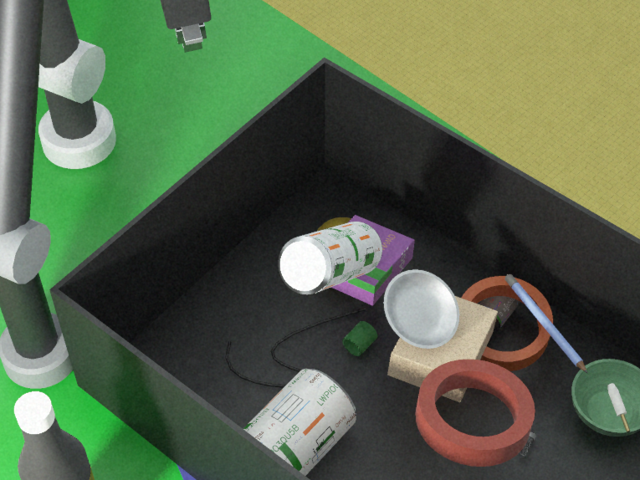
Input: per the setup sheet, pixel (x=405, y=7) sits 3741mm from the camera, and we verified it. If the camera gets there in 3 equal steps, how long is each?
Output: Going by the figure you gave, it's 1247mm.
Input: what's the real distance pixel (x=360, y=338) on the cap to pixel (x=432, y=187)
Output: I get 246mm.
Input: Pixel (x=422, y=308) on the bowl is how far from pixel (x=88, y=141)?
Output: 621mm
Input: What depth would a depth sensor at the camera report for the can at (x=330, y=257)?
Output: 1488mm.
